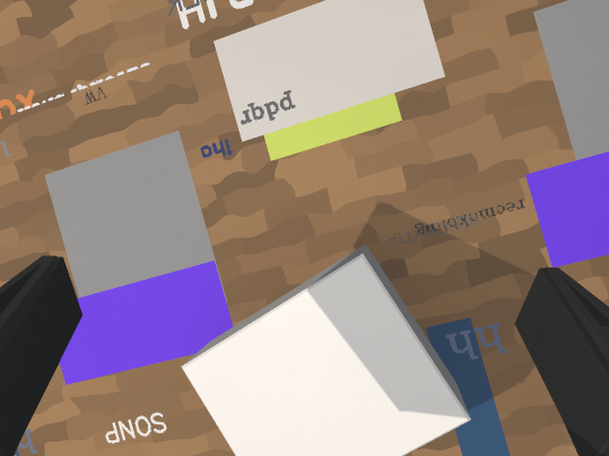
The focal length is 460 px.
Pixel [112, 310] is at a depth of 200 mm.
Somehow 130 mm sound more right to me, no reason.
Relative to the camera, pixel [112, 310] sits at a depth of 200 mm.
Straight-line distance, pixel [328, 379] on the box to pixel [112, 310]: 102 mm.
